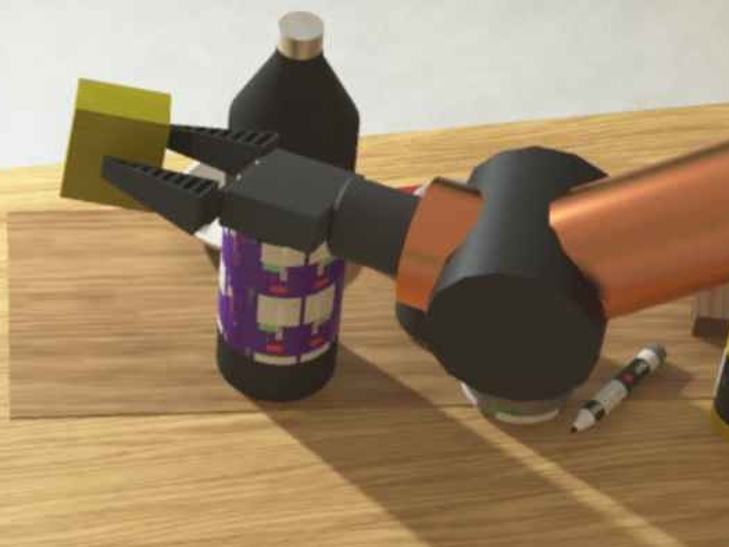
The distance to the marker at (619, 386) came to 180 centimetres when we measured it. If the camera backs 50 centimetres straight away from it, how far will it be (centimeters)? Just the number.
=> 230
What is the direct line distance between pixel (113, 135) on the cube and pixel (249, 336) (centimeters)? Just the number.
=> 27
